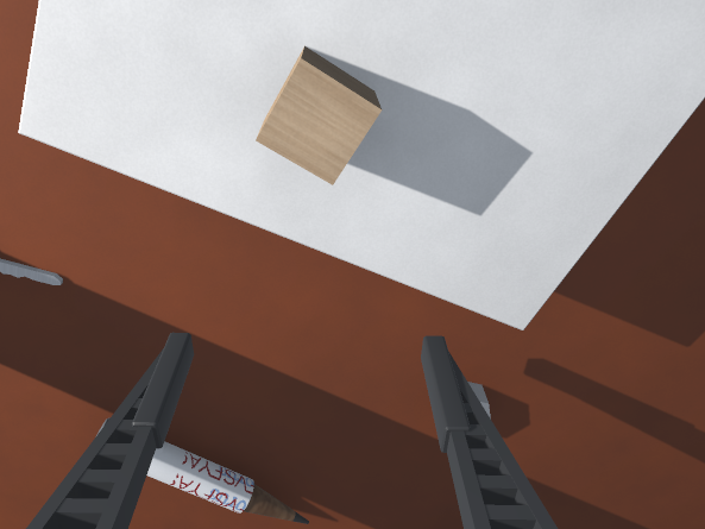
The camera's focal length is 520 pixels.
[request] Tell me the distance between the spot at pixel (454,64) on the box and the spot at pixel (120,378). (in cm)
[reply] 21.9 centimeters.
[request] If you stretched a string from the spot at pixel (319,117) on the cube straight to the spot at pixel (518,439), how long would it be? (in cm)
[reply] 23.4 centimeters.
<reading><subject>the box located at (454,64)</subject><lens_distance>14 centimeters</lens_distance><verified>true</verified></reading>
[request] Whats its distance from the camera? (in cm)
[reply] 14 centimeters.
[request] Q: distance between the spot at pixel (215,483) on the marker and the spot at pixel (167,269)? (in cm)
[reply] 12.3 centimeters.
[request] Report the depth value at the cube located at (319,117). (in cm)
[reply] 12.3 centimeters.
